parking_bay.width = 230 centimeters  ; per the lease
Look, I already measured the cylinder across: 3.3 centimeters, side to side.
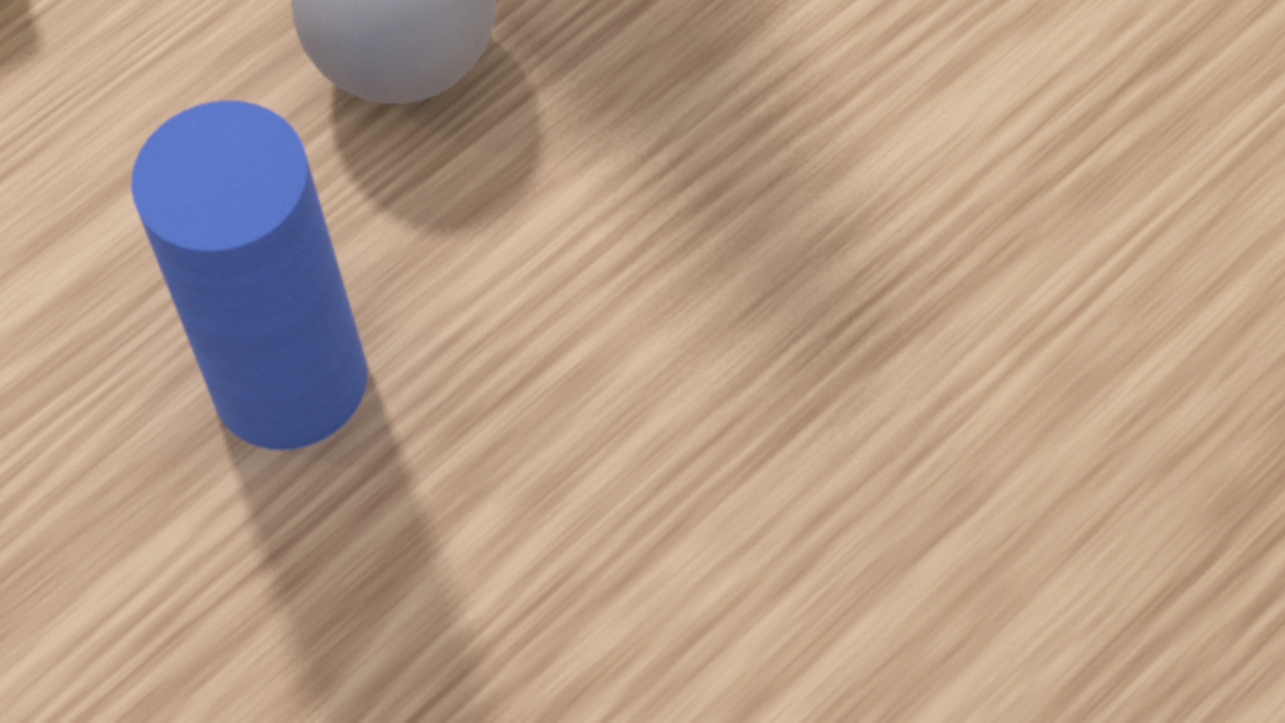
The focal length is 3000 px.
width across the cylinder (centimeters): 3.3
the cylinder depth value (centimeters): 58
